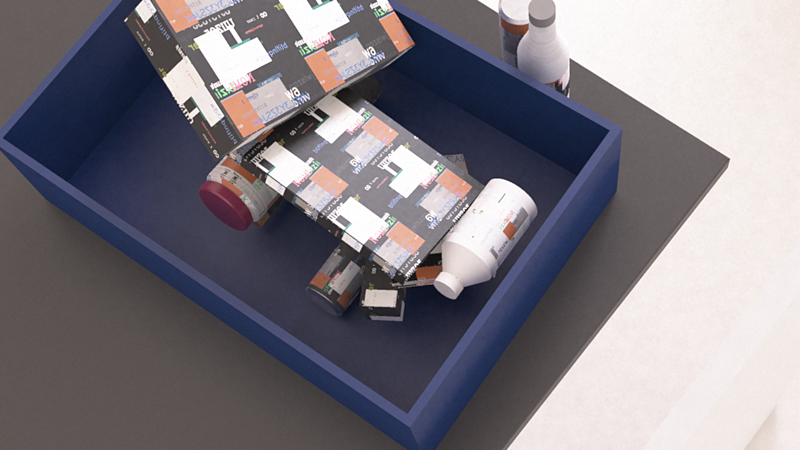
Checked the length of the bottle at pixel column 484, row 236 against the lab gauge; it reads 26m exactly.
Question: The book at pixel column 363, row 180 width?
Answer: 0.21m.

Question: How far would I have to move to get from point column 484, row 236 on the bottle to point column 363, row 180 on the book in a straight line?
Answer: 0.14m.

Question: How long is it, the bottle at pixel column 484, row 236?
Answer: 26m can't be right. It looks like about 0.14m.

